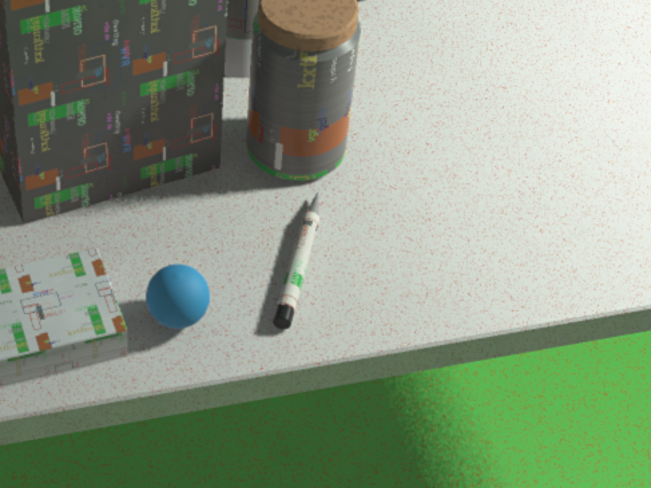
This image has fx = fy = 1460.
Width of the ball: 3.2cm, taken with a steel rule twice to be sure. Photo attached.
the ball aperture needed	3.2cm
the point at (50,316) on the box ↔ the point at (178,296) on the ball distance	6.6cm
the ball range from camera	74.1cm
